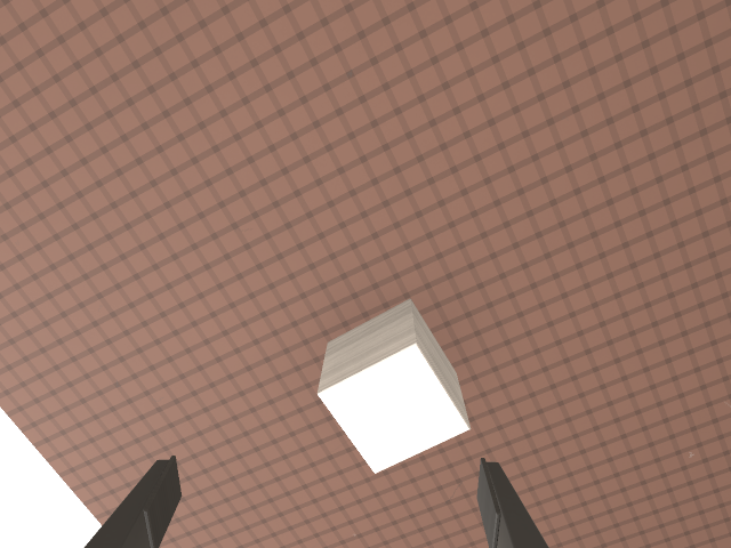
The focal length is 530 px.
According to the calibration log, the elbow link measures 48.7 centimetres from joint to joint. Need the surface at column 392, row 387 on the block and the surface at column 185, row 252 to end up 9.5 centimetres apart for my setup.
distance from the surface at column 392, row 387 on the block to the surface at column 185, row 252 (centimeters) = 10.8
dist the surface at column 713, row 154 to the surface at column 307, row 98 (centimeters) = 16.3
